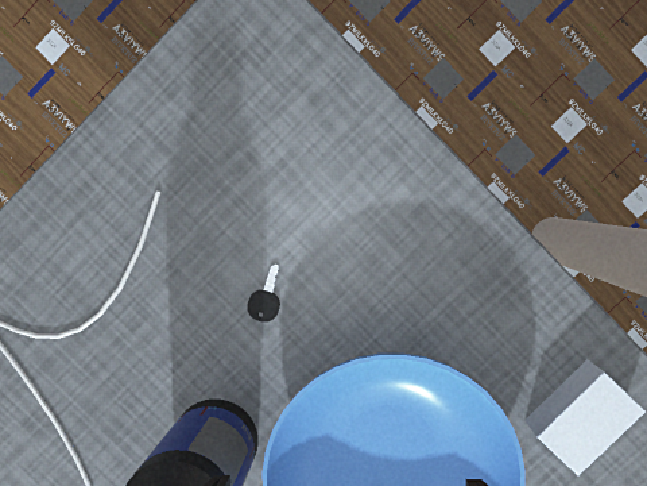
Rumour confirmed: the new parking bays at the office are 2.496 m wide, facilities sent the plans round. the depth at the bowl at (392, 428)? Approximately 0.397 m
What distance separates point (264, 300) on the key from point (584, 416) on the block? Approximately 0.239 m
